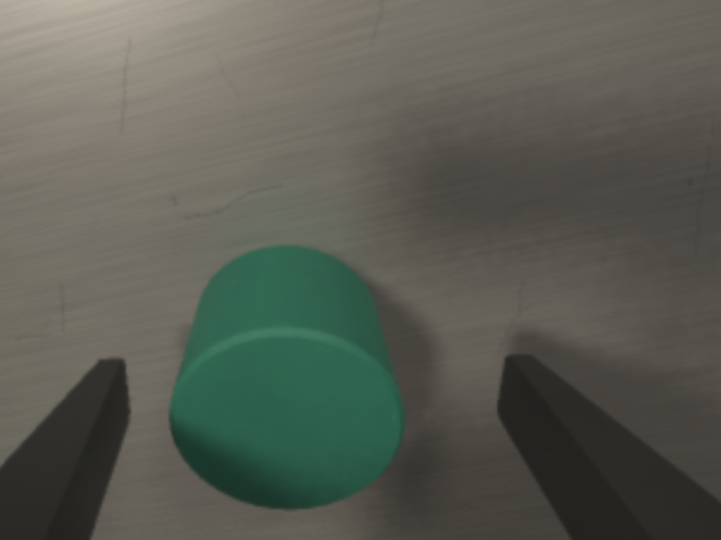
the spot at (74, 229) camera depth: 4.2 inches
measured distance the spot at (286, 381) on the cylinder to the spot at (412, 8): 2.8 inches
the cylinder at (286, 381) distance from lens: 3.7 inches
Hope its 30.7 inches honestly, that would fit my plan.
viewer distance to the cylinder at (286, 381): 3.7 inches
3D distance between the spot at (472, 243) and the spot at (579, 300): 1.2 inches
